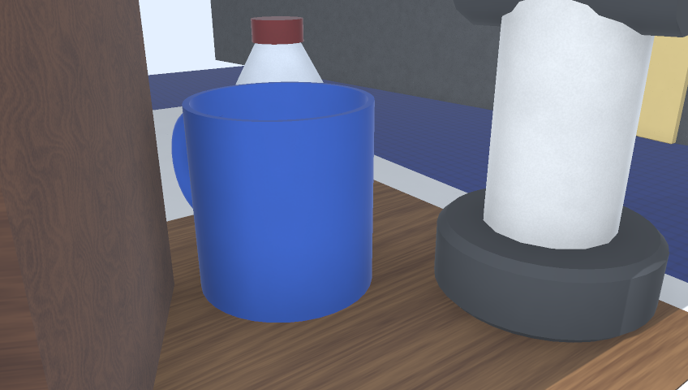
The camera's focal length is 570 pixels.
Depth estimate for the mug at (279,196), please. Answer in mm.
236
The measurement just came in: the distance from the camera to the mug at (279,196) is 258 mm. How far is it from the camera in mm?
258
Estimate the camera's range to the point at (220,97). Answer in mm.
316
